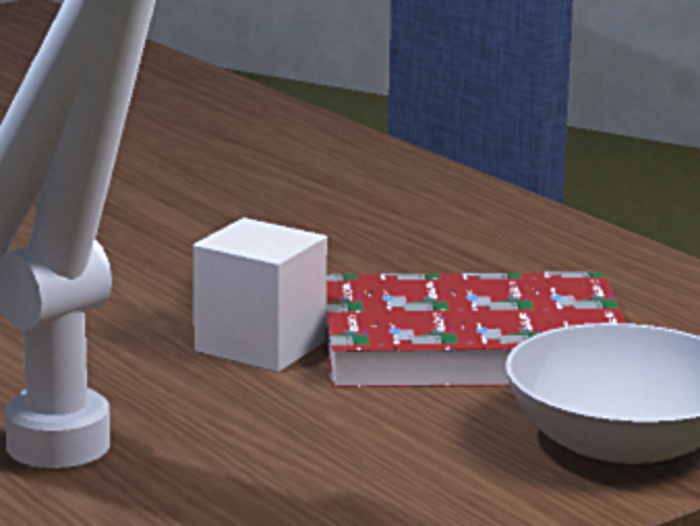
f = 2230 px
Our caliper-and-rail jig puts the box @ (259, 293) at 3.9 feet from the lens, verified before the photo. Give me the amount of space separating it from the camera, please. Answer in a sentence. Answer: The distance between the lens and the box @ (259, 293) is 3.9 feet.
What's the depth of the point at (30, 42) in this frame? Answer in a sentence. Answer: The point at (30, 42) has a depth from the camera of 6 feet.
